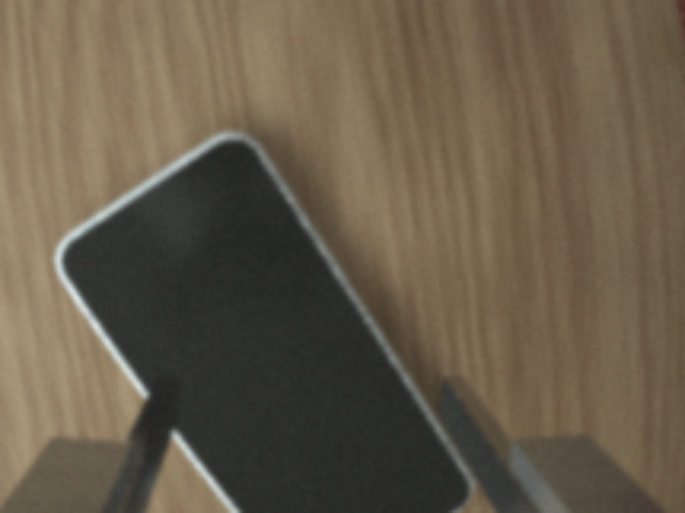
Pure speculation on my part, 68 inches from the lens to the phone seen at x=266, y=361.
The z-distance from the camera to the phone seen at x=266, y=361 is 8 inches.
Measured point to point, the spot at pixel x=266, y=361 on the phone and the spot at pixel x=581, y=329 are 4 inches apart.
